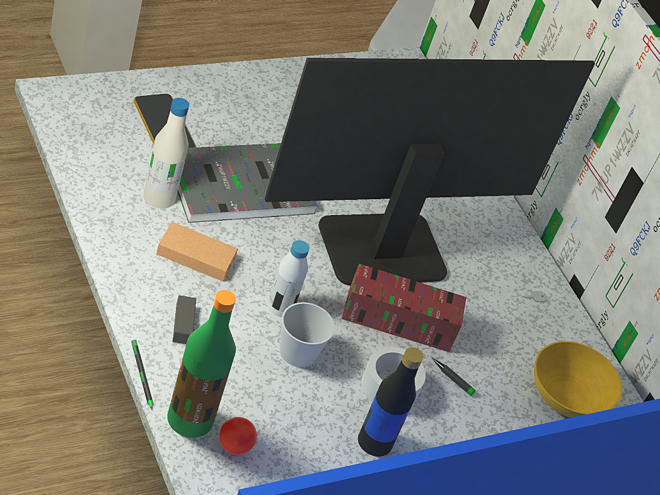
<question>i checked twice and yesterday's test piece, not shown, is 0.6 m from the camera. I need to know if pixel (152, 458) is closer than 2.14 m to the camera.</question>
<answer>No.</answer>
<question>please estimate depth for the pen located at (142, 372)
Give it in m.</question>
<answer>2.41 m.</answer>
